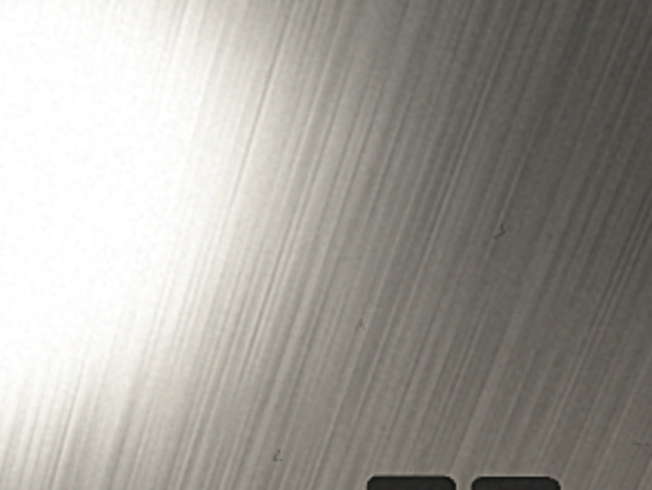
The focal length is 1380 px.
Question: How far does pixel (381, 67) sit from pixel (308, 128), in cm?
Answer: 1.8

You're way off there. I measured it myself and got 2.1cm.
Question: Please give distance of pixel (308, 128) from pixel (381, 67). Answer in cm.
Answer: 2.1

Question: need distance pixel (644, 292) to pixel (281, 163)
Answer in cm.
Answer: 8.5

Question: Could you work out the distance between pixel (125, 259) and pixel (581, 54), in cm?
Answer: 11.1

